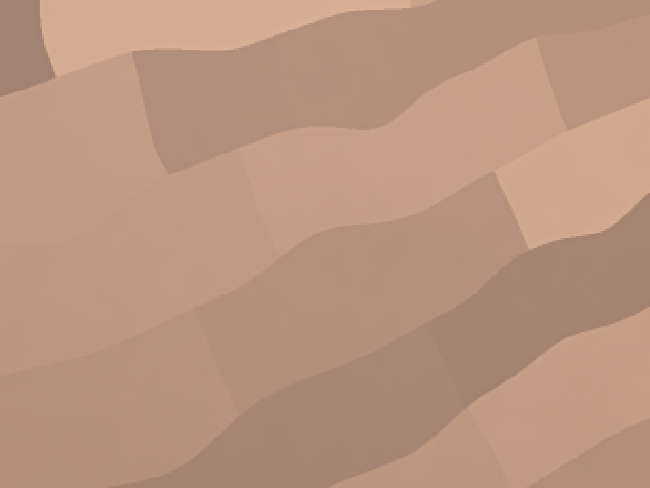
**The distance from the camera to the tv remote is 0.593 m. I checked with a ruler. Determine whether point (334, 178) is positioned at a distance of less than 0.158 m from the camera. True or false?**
False.

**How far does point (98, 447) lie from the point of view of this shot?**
Around 0.17 m.

